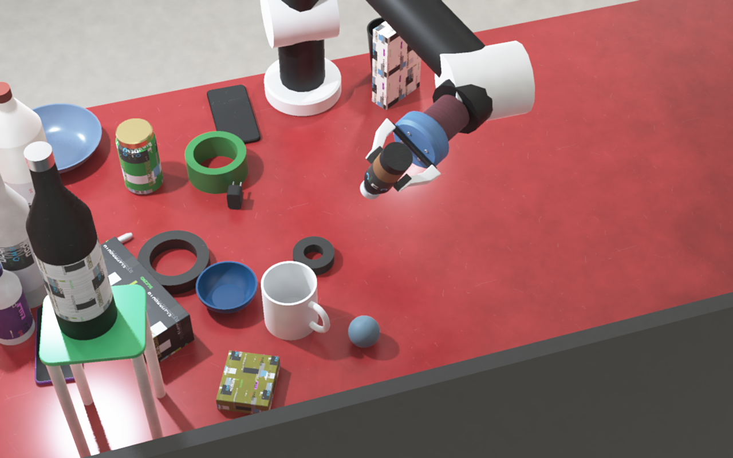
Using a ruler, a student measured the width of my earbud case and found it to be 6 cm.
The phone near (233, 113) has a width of 7 cm.
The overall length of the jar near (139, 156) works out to 13 cm.
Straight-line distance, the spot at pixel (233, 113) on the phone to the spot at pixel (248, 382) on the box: 59 cm.
